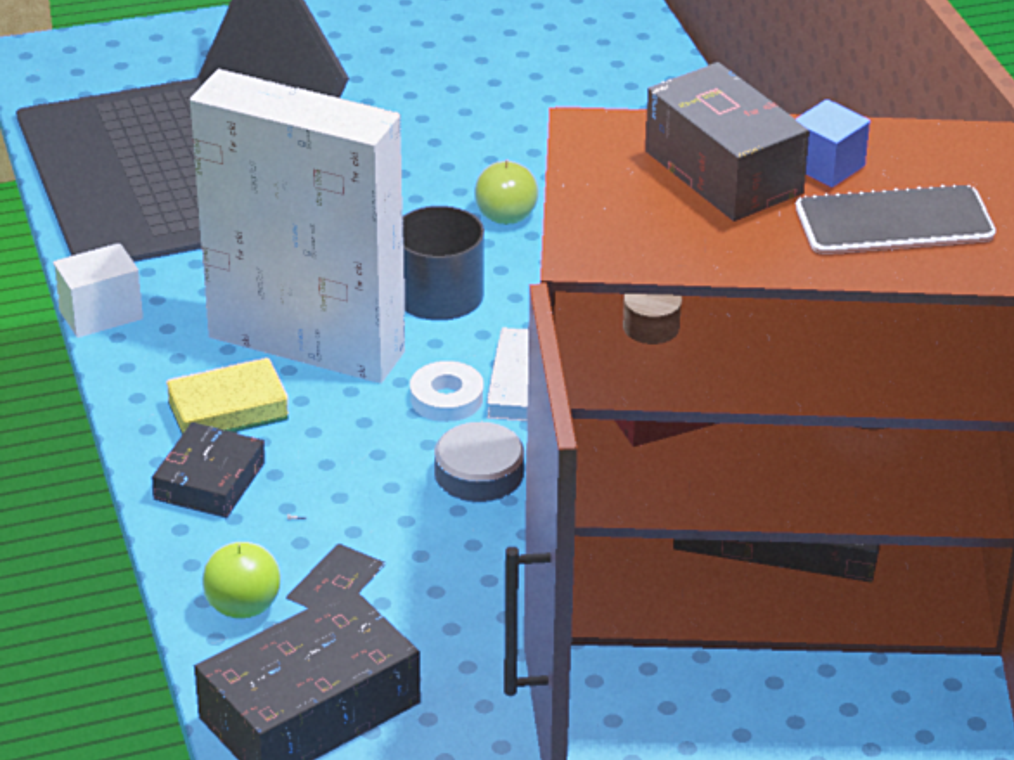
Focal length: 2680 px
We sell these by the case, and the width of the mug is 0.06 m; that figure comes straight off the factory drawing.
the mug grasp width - 0.06 m
